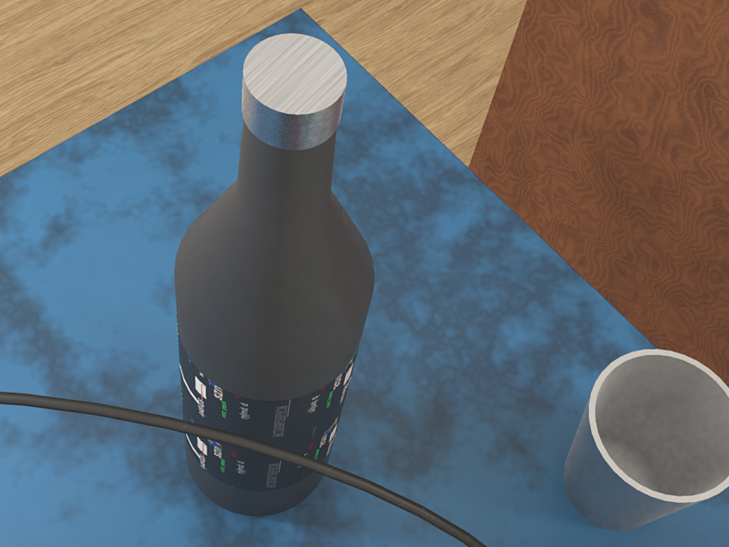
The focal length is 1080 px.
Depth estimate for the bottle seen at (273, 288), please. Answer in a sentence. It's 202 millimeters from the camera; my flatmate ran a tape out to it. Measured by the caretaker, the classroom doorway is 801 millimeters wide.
You said it's 202 millimeters.
